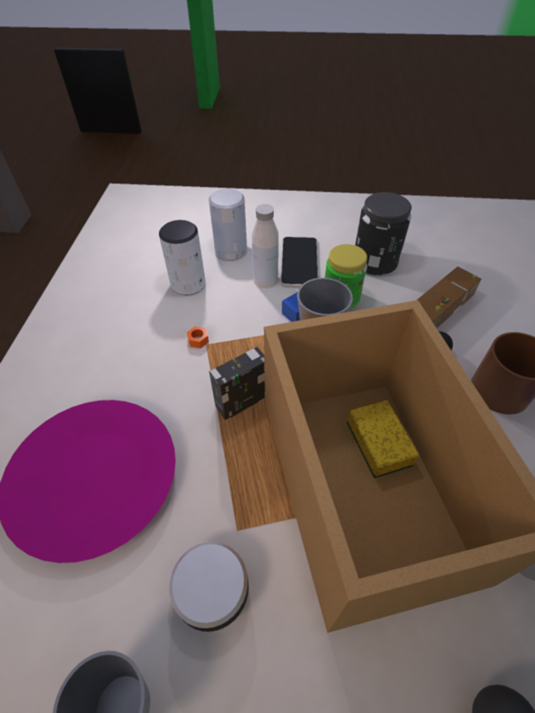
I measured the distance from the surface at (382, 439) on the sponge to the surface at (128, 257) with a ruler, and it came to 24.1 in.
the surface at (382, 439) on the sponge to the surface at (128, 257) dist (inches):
24.1
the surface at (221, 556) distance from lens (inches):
19.1
